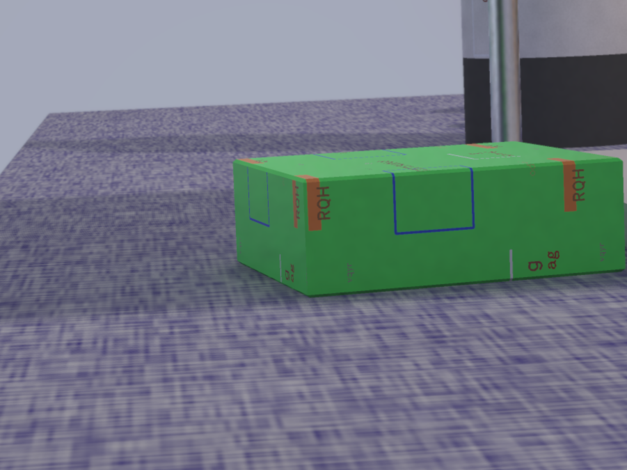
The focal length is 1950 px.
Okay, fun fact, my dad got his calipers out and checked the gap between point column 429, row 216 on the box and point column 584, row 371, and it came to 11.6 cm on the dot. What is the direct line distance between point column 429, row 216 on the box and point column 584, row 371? 11.6 cm
